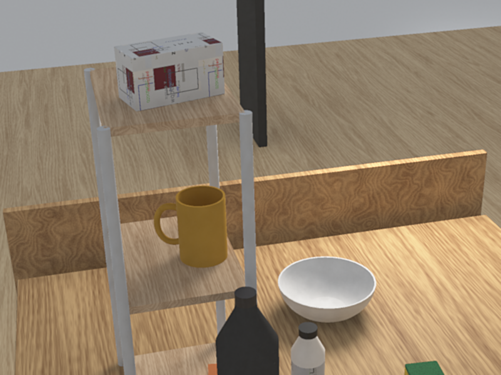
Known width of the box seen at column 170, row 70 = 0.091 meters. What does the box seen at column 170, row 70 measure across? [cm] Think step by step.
Physical span = 9.1 cm, as given
So the width is 9.1 cm.
